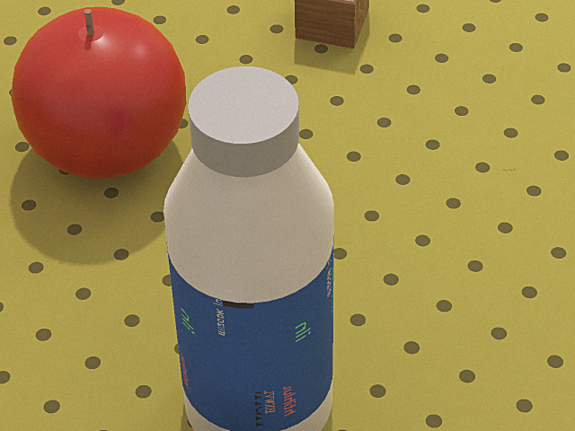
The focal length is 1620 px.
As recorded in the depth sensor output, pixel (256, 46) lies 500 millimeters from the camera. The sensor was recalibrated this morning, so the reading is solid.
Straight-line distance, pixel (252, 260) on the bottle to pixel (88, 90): 107 millimeters.
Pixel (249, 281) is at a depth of 348 millimeters.
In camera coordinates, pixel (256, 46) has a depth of 500 millimeters.
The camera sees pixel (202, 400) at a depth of 389 millimeters.
